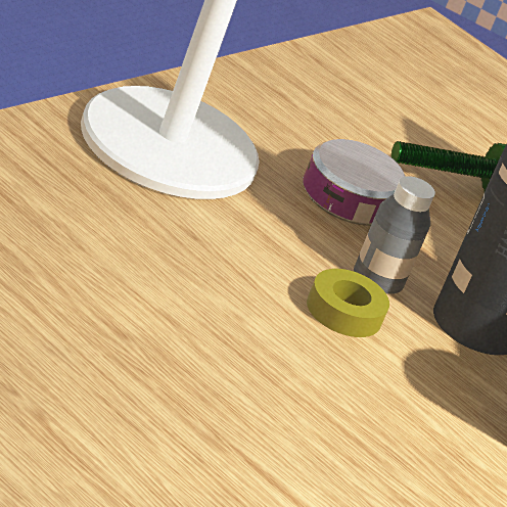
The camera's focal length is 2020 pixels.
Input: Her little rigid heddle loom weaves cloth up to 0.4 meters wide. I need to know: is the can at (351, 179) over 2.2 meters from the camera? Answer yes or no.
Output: no
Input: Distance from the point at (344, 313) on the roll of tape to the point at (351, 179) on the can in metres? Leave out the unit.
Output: 0.2
